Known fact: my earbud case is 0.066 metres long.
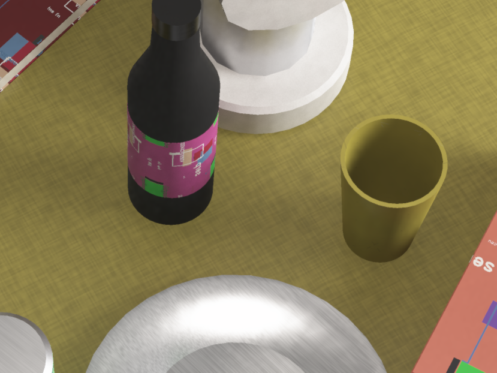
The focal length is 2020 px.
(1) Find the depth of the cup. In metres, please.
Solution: 1.38
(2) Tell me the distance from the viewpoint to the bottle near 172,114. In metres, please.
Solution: 1.28
